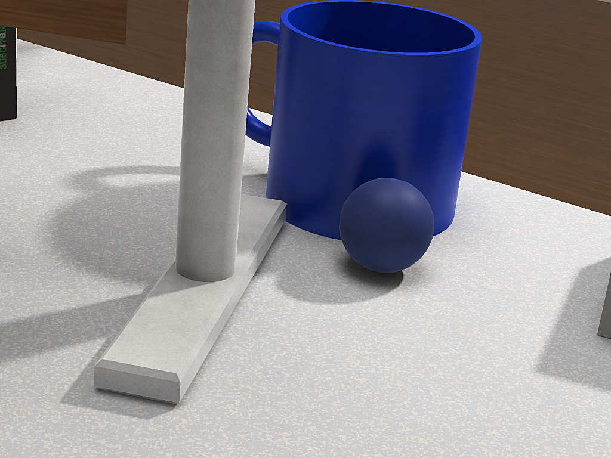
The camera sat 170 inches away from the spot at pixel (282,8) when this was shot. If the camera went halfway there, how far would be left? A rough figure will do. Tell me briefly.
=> That comes to 85 inches.
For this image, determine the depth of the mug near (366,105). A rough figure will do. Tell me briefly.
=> The camera sees the mug near (366,105) at a depth of 20 inches.
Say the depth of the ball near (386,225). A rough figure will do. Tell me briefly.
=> The depth of the ball near (386,225) is 19 inches.
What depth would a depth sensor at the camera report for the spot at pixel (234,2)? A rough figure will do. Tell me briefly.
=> The spot at pixel (234,2) has a depth from the camera of 16 inches.
